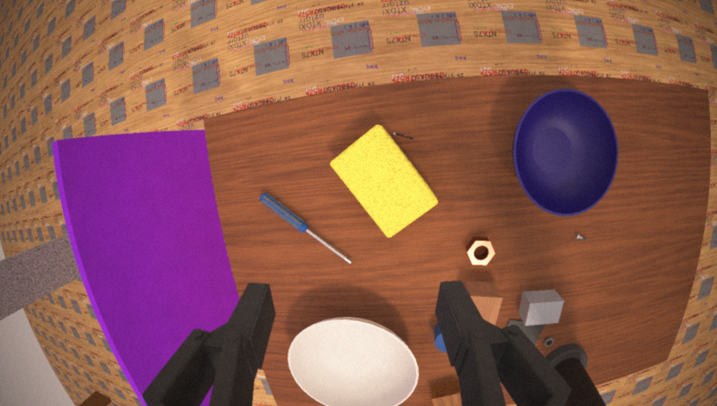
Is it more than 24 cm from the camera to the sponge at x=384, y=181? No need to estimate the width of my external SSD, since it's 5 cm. yes
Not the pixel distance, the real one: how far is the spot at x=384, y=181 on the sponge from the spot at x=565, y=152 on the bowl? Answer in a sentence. I'd say 24 cm.
